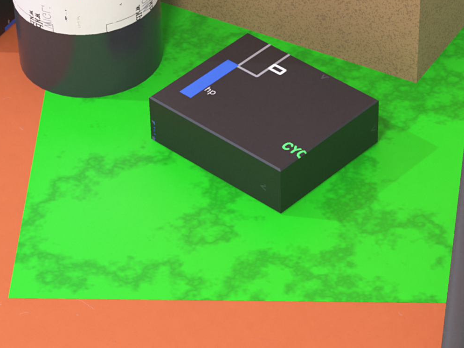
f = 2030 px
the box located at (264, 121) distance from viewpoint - 977 millimetres
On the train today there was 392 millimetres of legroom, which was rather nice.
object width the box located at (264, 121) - 92 millimetres
